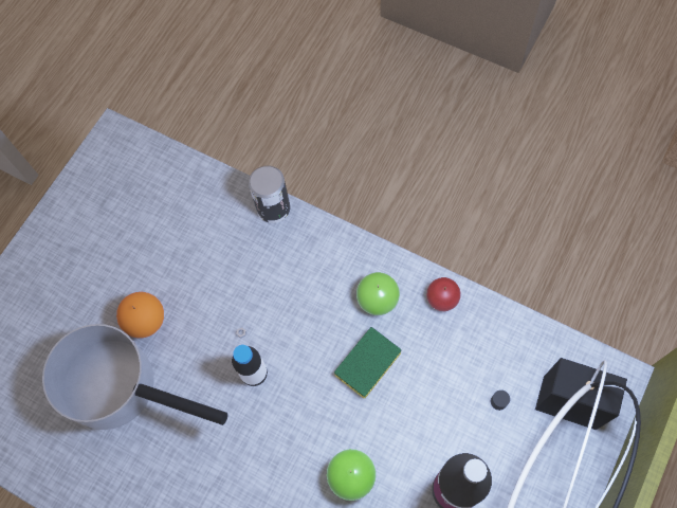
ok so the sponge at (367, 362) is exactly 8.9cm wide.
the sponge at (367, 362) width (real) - 8.9cm
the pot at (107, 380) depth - 186.1cm
